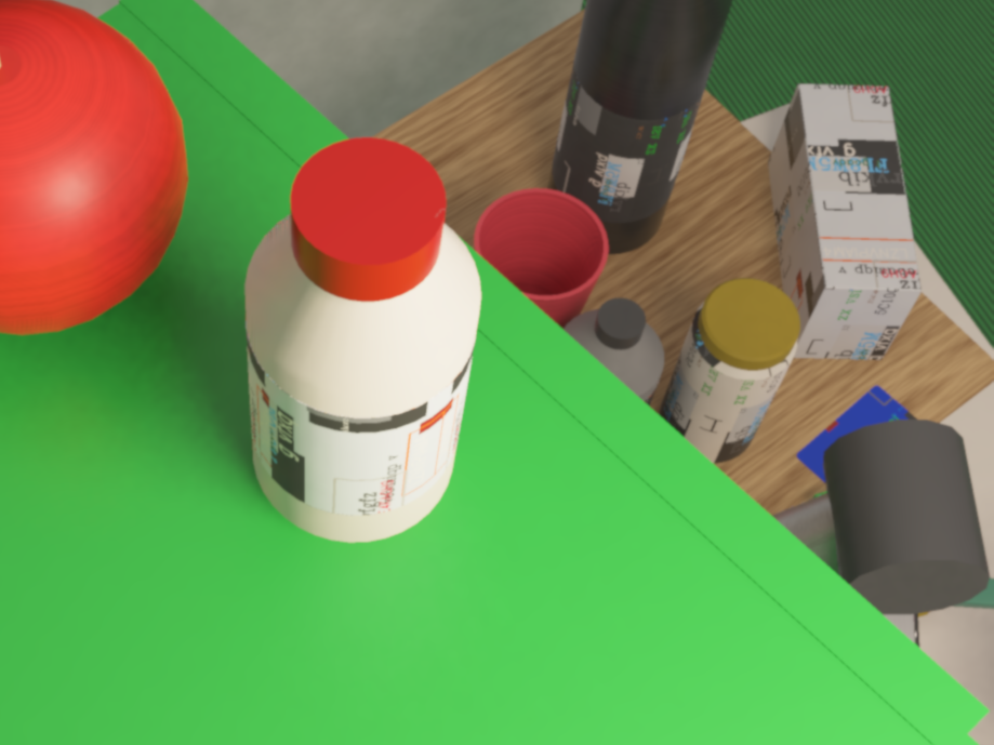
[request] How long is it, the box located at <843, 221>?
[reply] 193 mm
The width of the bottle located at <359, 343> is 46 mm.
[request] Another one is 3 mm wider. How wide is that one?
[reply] 49 mm
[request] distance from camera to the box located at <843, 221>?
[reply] 1147 mm
